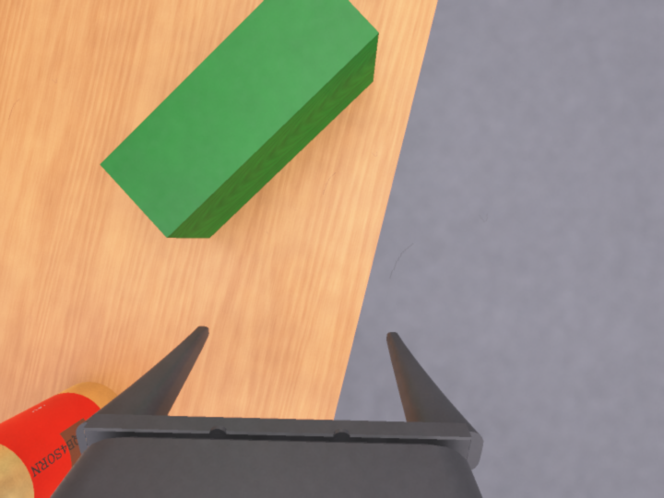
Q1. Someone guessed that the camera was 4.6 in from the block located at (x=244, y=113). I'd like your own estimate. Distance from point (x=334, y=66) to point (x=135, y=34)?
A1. ~5.1 in

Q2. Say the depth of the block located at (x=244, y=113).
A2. I'd estimate 6 in.

